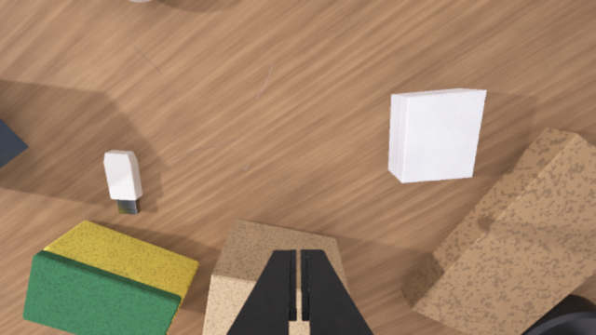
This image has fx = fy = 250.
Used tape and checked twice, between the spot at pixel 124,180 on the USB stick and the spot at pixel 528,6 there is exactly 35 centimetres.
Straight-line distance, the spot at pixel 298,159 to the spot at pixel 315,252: 10 centimetres.
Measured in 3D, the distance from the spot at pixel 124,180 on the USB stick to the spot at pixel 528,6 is 35 centimetres.
